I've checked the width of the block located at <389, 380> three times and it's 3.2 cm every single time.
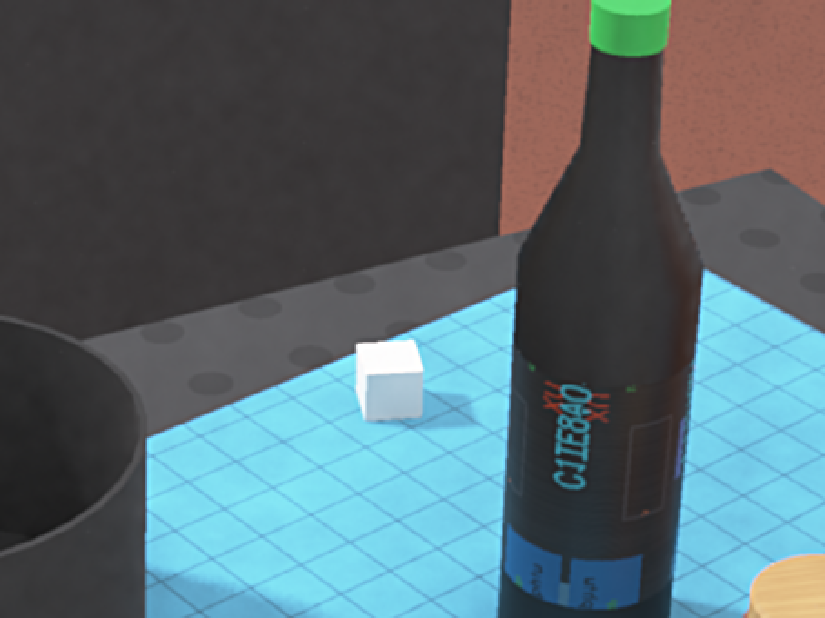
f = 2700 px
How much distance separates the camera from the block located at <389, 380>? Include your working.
True size = 3.2 cm (given)
Edge pixels: (357, 381), (422, 381)
Size in pixels = 422 − 357 = 65 px
Distance = focal length × true size ÷ size in pixels = 2700 × 3.2 ÷ 65 = 132.9 cm
